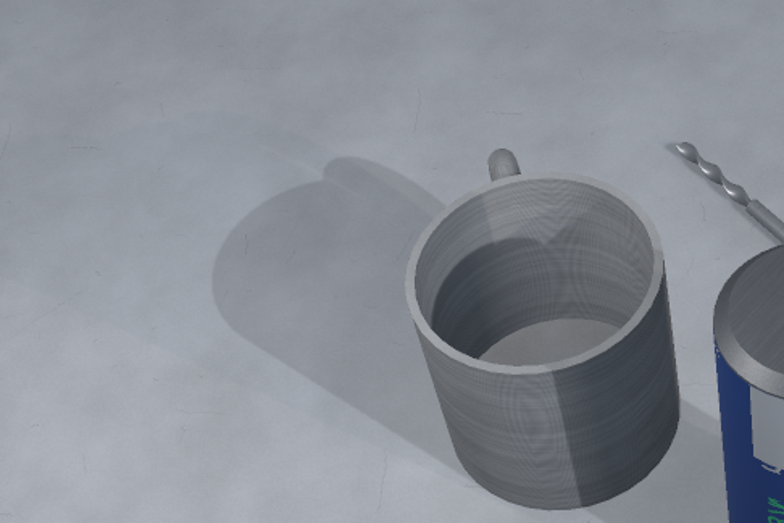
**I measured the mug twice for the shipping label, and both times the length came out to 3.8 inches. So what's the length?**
3.8 inches.

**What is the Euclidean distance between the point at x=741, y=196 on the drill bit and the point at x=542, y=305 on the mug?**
3.1 inches.

